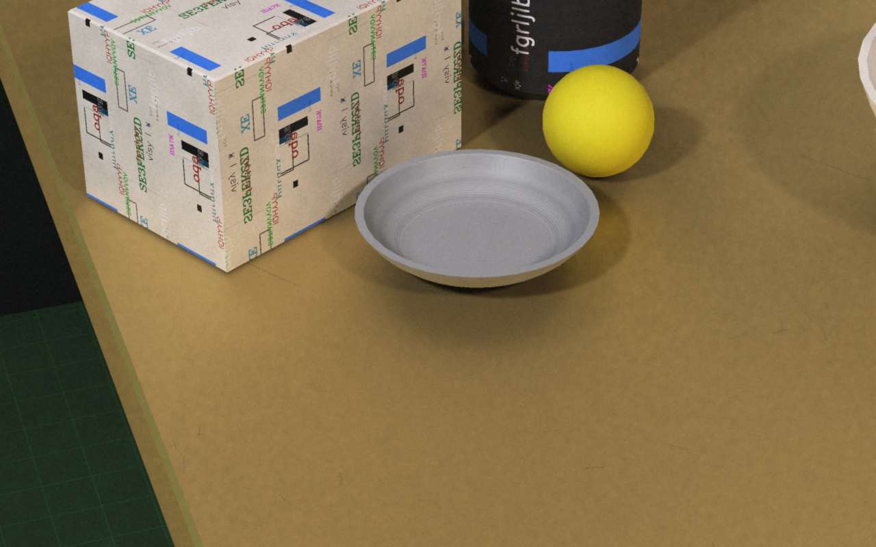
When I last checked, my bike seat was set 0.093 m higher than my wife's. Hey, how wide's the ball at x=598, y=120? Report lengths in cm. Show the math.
Distance ≈ 80.8 cm
Endpoints: (543, 121), (653, 121)
Span in pixels = 653 - 543 = 110 px
Focal length ≈ 2300 px
True span = distance × span in pixels / focal length = 80.8 × 110 / 2300 = 3.9 cm
